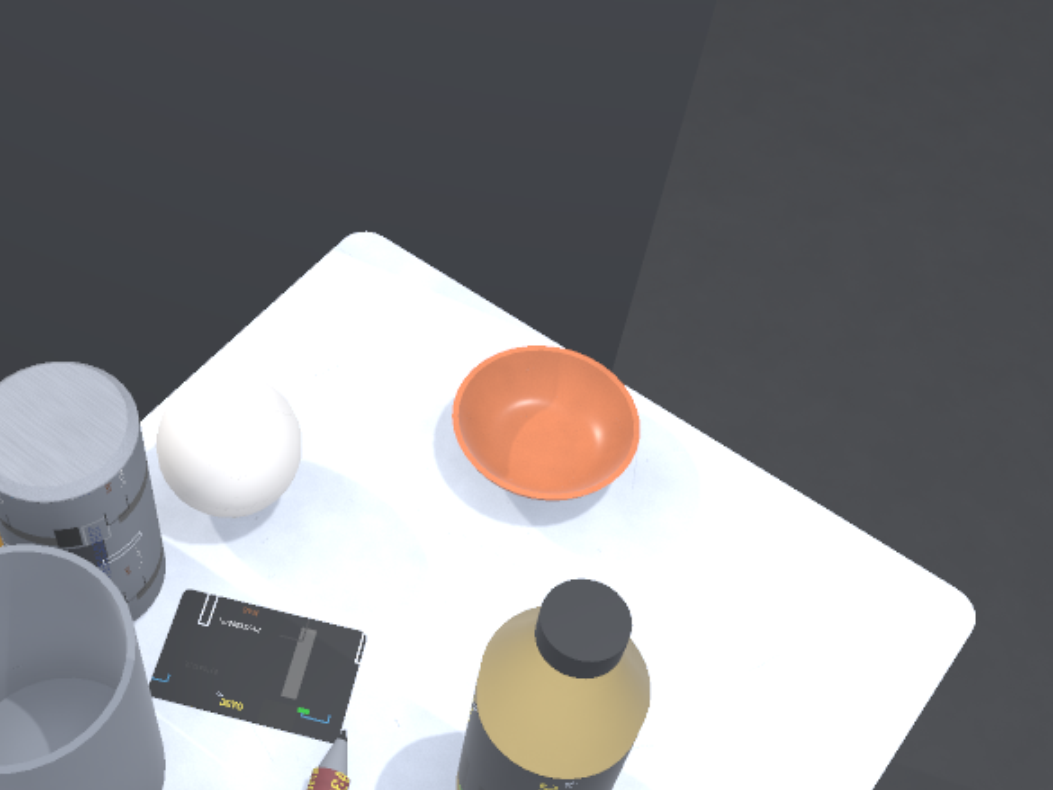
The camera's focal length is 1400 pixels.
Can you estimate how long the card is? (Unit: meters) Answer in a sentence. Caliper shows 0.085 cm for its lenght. About 0.085 m, going by the photo. Is 0.085 cm a typo?
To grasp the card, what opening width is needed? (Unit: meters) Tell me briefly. Just about 0.052 m.
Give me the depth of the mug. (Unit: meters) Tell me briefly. Roughly 0.602 m from the viewpoint.
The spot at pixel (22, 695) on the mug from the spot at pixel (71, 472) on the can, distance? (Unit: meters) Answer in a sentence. That's roughly 0.129 m.
